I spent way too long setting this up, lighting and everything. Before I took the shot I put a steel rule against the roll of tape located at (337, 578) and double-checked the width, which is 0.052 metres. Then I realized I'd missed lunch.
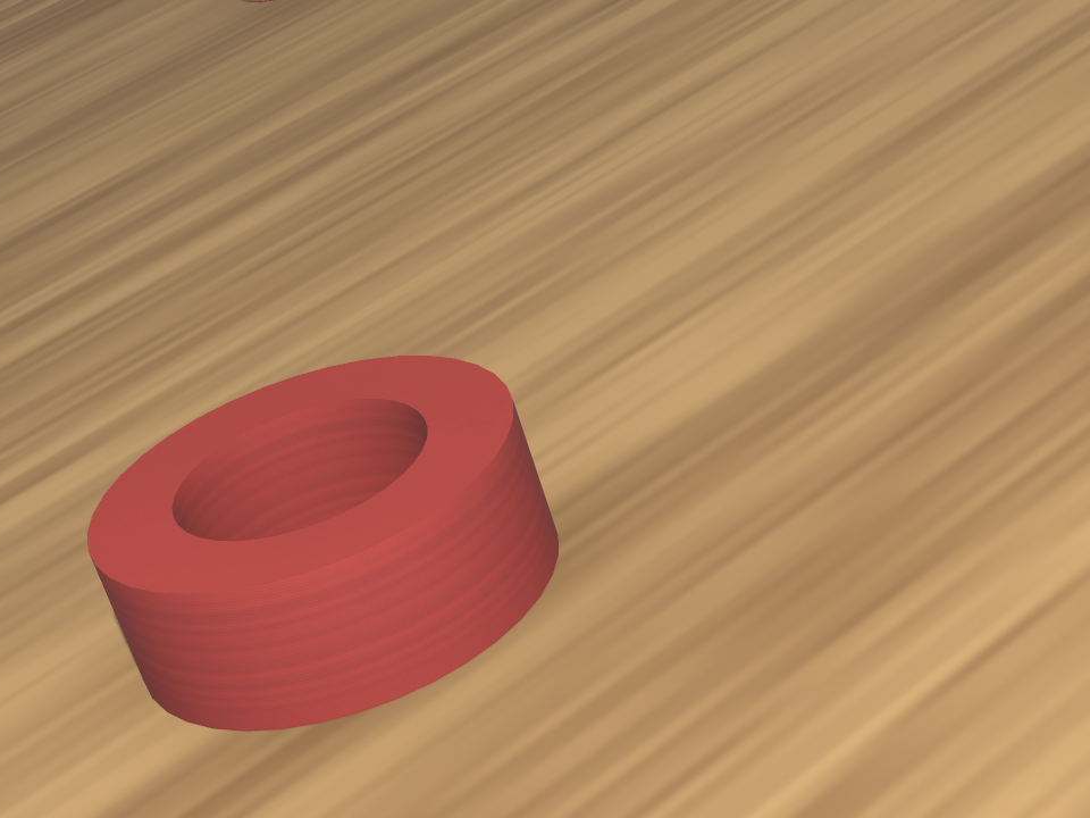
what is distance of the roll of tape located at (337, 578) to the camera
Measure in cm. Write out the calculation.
Physical size: about 5.2 cm (as stated)
Edge pixels: (117, 619), (535, 469)
Size in the image = sqrt((535 - 117)^2 + (619 - 469)^2) = 444 px
Focal length: about 2670 px
Depth = focal length * physical size / size in the image = 2670 * 5.2 / 444 = 31.3 cm
